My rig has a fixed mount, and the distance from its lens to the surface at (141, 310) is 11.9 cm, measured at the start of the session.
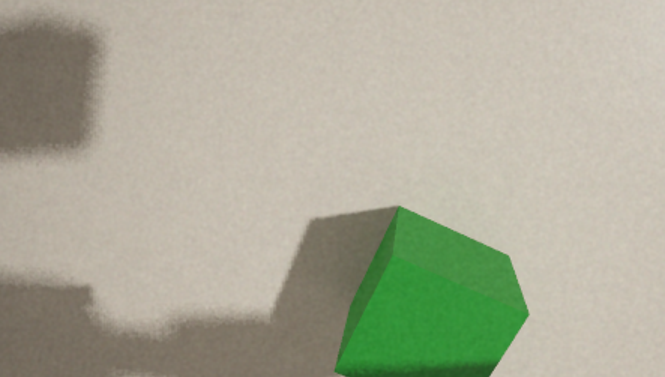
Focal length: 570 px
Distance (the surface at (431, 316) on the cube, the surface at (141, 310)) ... 6.8 cm
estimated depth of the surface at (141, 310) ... 11.9 cm
